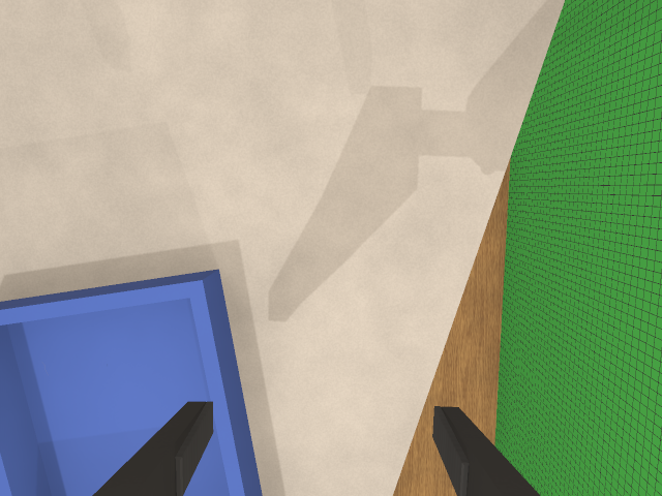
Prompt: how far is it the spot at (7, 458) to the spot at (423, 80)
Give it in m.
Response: 0.21 m.

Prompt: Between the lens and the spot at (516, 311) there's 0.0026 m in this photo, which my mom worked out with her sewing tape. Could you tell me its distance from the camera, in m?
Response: That 0.0026 m doesn't fit this picture. I'd estimate 0.75 m.

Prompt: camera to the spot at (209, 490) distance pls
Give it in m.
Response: 0.18 m.

